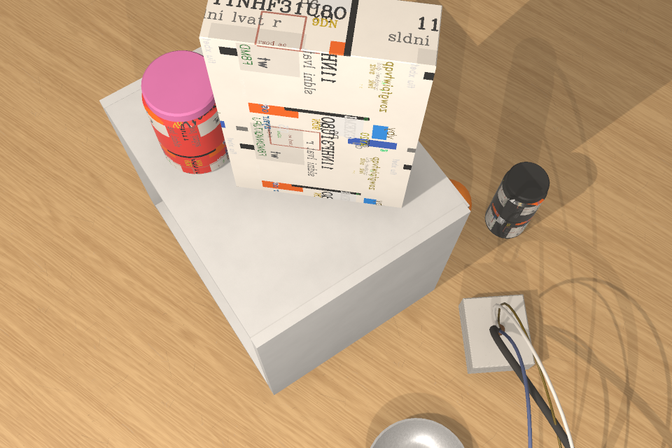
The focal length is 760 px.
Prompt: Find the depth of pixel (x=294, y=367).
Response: About 101 centimeters

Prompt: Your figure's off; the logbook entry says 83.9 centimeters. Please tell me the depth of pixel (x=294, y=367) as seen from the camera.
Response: 83.9 centimeters

